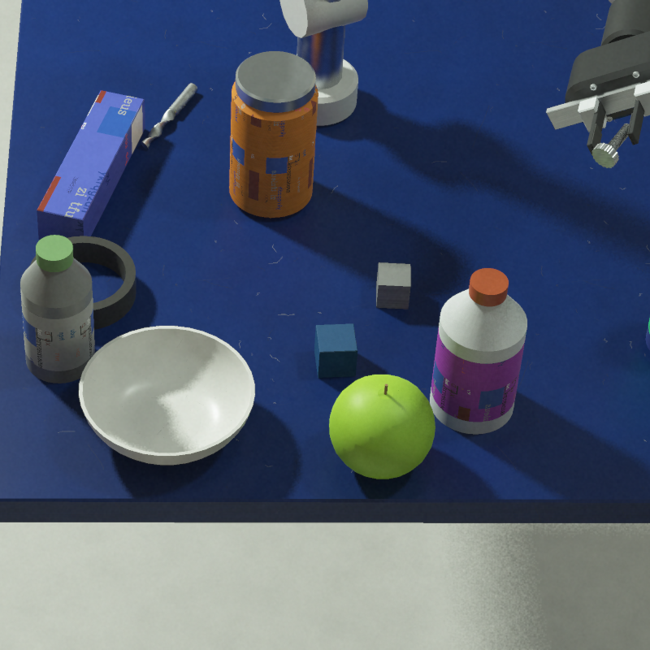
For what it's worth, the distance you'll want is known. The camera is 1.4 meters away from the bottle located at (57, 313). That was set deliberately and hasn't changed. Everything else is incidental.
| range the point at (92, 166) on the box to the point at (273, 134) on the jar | 0.14 meters |
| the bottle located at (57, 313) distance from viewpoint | 1.4 meters |
